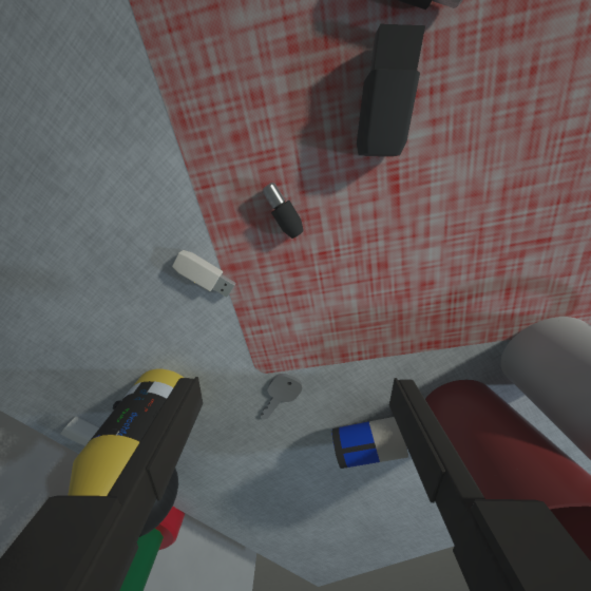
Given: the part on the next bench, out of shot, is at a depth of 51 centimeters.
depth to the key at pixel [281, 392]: 23 centimeters
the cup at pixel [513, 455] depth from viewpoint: 16 centimeters
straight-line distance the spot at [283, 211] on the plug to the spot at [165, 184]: 8 centimeters
